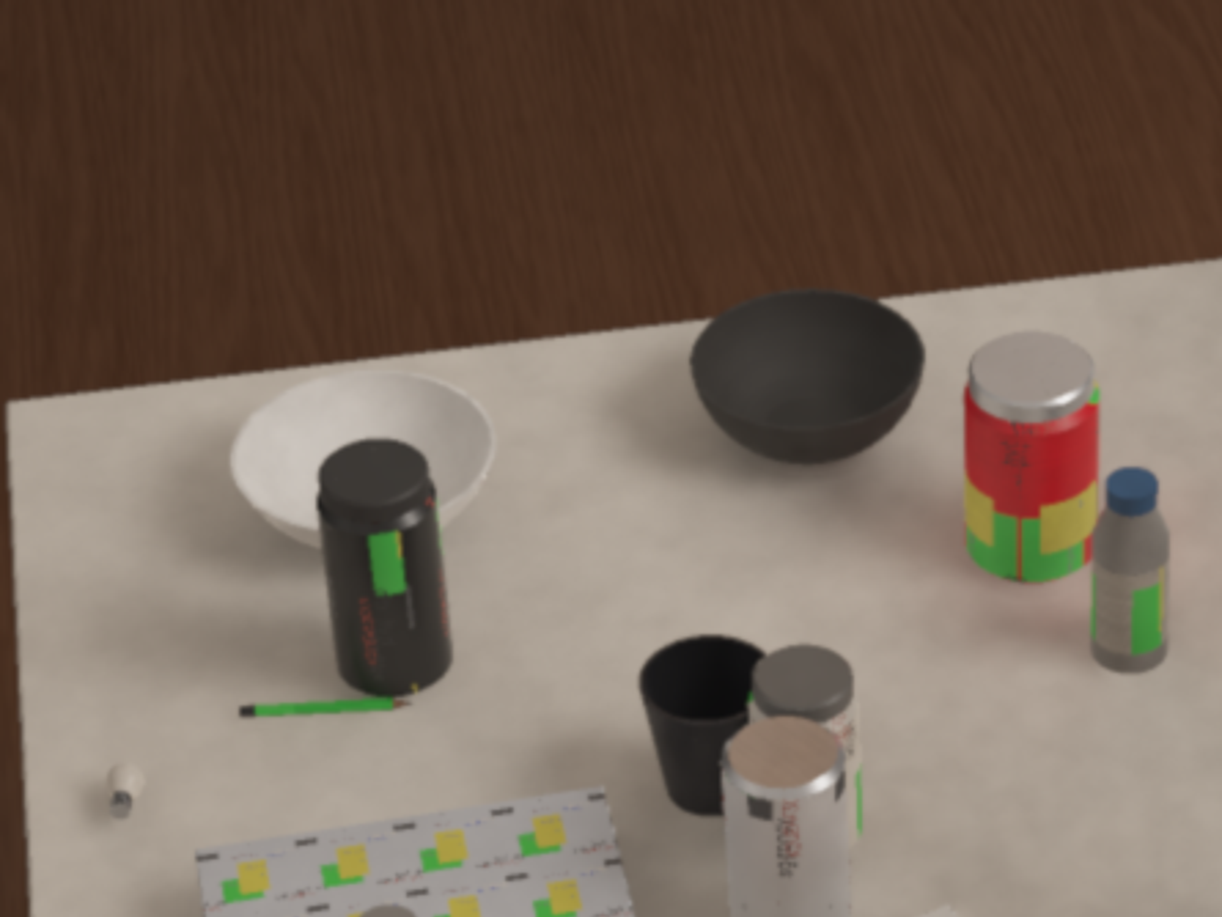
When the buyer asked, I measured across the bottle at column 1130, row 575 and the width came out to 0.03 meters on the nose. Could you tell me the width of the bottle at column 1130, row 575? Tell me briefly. 0.03 meters wide.
